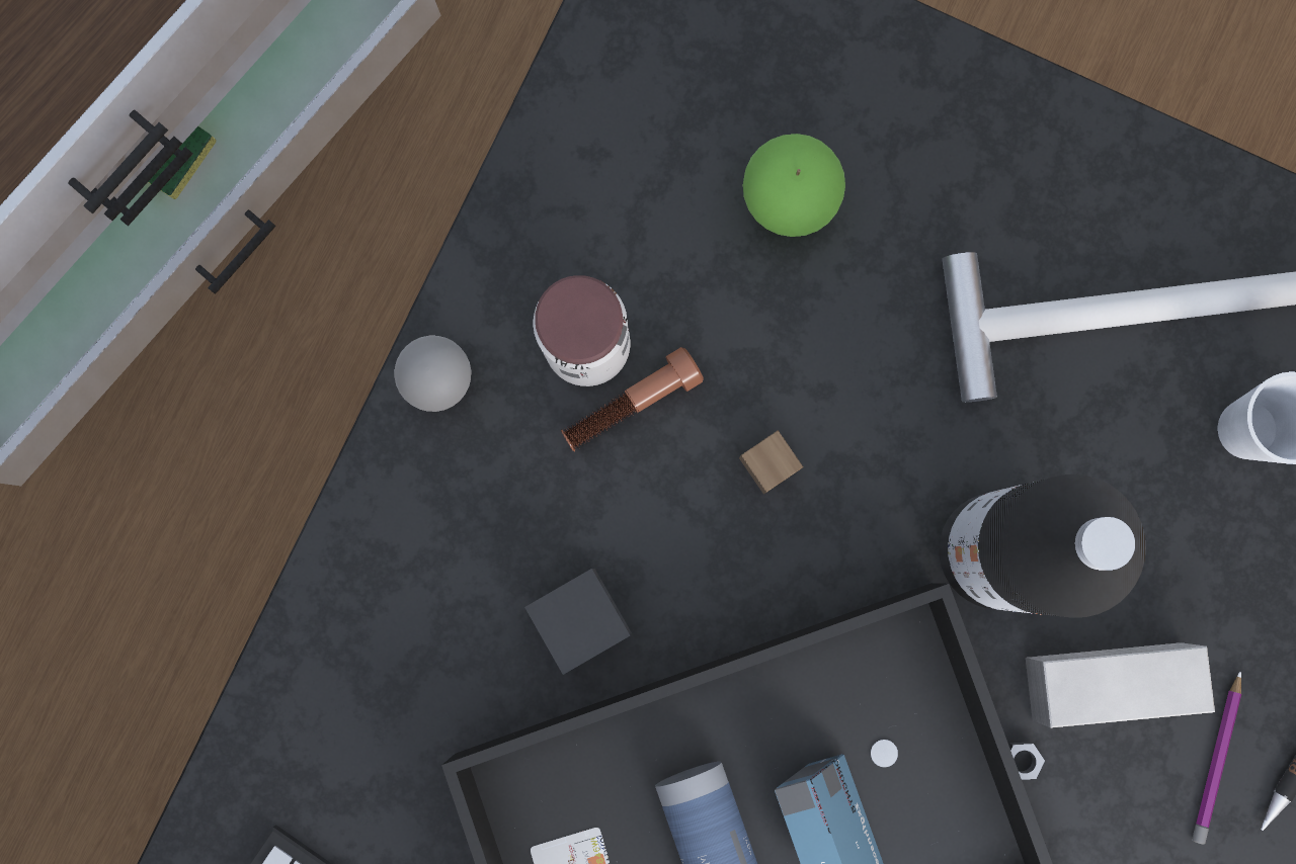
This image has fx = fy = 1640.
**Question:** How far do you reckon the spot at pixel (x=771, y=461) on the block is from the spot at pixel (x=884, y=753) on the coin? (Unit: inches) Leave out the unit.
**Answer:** 9.2

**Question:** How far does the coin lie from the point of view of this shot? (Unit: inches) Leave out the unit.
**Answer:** 48.1

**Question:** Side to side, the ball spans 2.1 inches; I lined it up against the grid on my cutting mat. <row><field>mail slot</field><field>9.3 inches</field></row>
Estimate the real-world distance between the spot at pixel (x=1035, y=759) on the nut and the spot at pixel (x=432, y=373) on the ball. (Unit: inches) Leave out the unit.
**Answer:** 20.3

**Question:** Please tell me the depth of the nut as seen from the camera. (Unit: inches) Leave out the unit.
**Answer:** 46.7

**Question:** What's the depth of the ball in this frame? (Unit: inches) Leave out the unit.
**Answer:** 46.1

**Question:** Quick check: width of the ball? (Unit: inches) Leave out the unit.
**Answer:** 2.1

